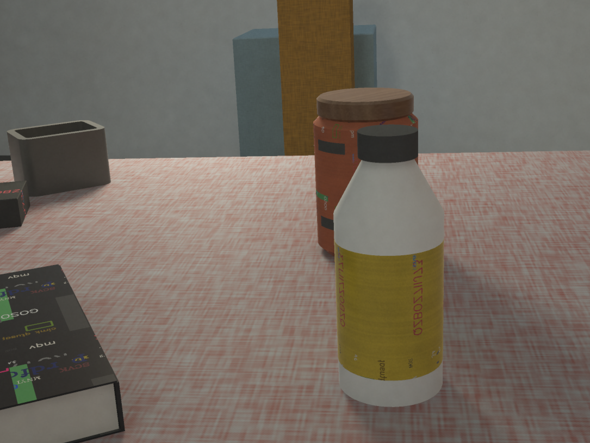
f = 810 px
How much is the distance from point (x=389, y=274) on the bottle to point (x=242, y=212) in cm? 38 centimeters
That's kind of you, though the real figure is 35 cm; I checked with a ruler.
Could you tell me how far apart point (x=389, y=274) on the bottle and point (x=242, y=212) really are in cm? 35 centimeters
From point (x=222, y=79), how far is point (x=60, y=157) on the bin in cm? 302 centimeters
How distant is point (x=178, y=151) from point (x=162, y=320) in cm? 347.6 centimeters
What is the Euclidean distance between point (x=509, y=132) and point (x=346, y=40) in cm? 129.4 centimeters
